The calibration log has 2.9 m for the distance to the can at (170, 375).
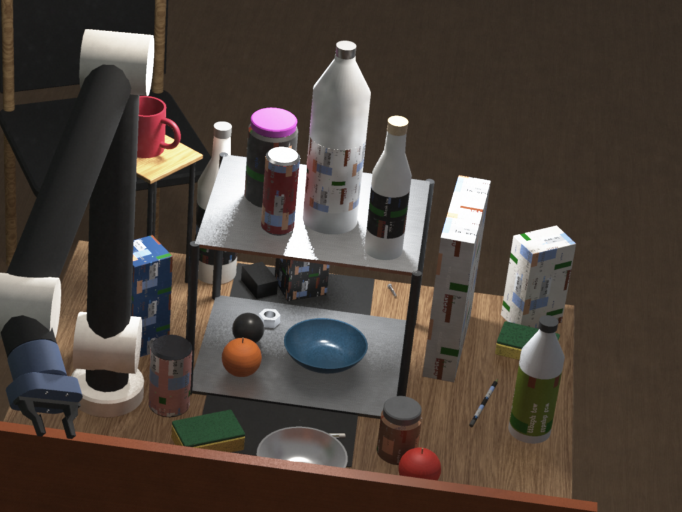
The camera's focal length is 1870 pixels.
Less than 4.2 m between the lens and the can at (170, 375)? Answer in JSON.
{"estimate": true}
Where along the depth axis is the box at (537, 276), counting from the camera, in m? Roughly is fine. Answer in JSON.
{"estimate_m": 3.2}
